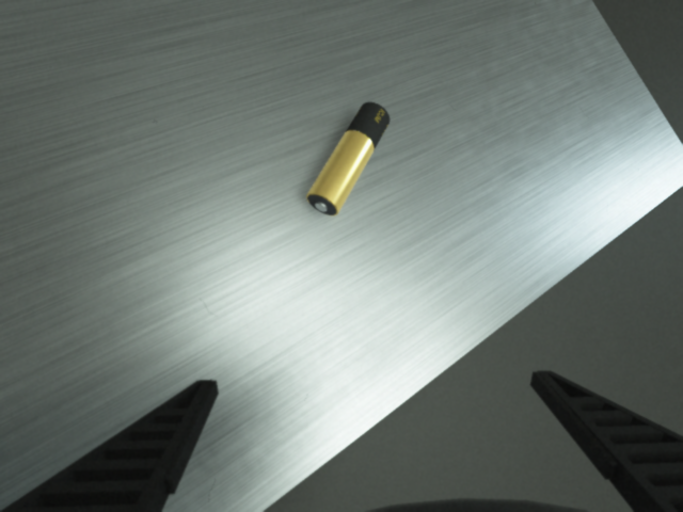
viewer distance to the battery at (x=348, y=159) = 0.134 m
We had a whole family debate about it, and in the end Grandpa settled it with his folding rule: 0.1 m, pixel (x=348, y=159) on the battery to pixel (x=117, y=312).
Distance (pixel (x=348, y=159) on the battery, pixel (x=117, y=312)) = 0.1 m
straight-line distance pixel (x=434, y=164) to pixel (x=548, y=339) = 0.1 m
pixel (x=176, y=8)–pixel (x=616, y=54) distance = 0.266 m
